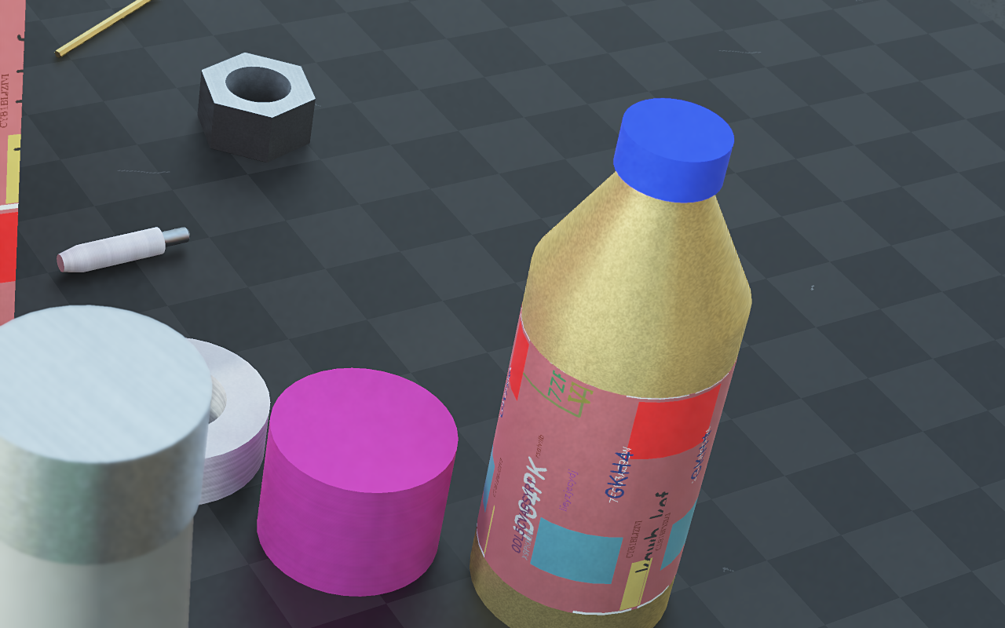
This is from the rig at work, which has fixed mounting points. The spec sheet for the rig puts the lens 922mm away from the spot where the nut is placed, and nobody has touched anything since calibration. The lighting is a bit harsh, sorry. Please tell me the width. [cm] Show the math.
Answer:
Depth ≈ 92.2 cm (from the question)
Edge pixels: (199, 100), (313, 114)
Span in the image = sqrt((313 - 199)^2 + (114 - 100)^2) = 115 px
Focal length ≈ 2300 px
Actual span = depth * span in the image / focal length = 92.2 * 115 / 2300 = 4.6 cm
